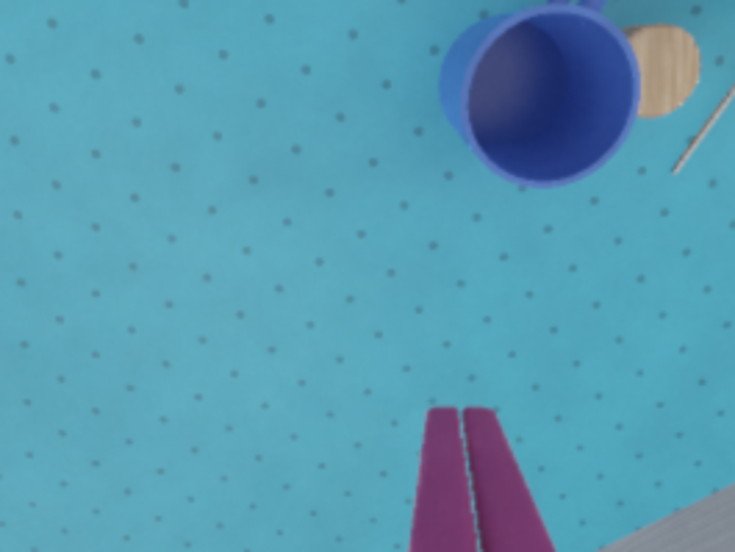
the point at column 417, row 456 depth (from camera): 381 millimetres
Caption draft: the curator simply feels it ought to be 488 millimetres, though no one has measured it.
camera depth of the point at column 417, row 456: 381 millimetres
